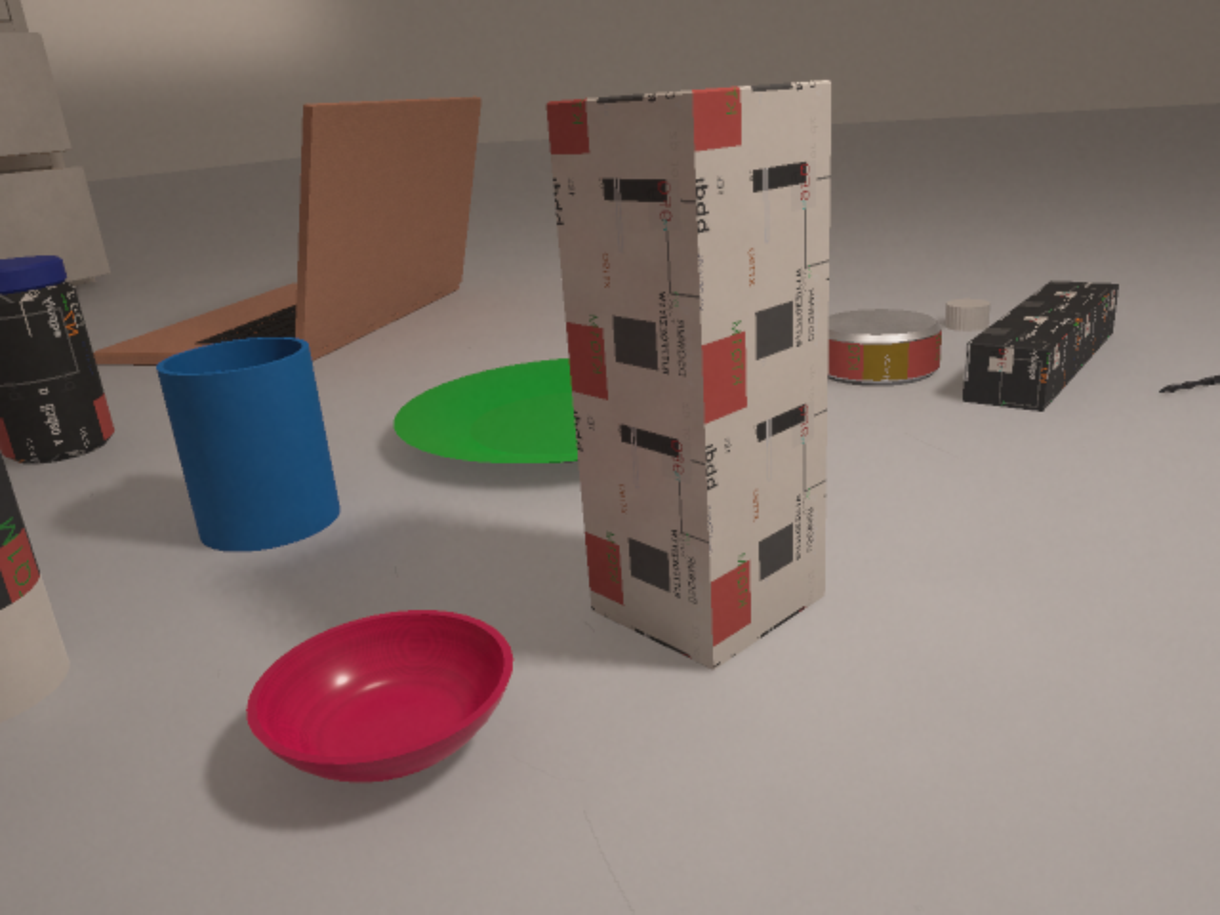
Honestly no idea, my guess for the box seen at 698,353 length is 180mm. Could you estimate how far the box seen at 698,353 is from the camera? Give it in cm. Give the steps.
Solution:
True size ≈ 19.0 cm
Endpoints: (688, 90), (729, 658)
Size in pixels = √((729 - 688)² + (658 - 90)²) = 569 px
Focal length ≈ 930 px
Distance from the camera = focal length × true size / size in pixels = 930 × 19.0 / 569 = 31.1 cm
